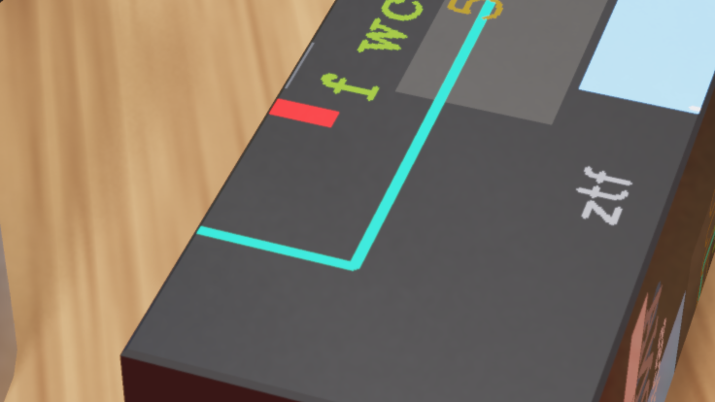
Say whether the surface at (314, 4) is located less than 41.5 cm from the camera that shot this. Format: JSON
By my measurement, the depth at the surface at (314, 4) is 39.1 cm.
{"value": true}

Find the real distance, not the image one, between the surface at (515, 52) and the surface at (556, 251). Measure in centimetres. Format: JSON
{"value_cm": 3.9}

